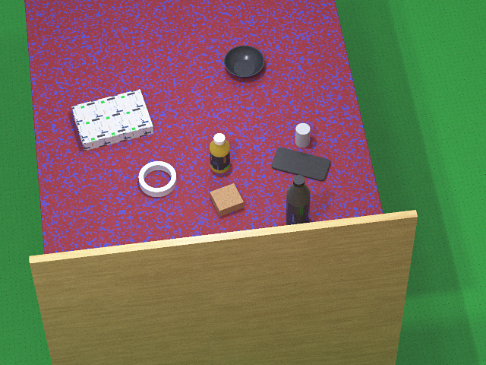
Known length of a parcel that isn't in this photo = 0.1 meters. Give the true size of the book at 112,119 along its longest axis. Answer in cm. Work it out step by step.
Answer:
Depth ≈ 436.1 cm
Opposite edges: (77, 128), (147, 111)
Size in the image = √((147 - 77)² + (128 - 111)²) = 72 px
Focal length ≈ 1580 px
True size = depth × size in the image / focal length = 436.1 × 72 / 1580 = 19.9 cm
